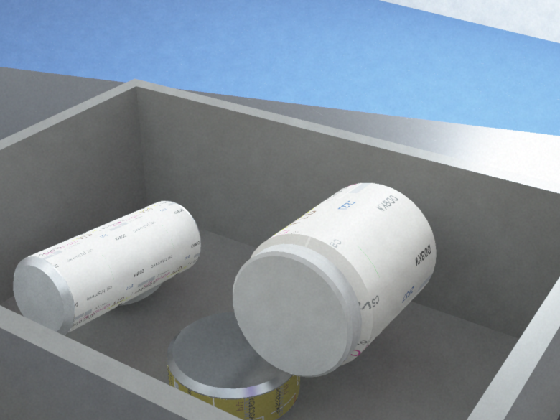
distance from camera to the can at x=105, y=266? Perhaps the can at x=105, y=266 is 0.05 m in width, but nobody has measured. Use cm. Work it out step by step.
Actual span ≈ 5.1 cm
Endpoints: (92, 230), (123, 303)
Span in pixels = √((123 - 92)² + (303 - 230)²) = 79 px
Focal length ≈ 820 px
Distance = focal length × actual span / span in pixels = 820 × 5.1 / 79 = 52.9 cm
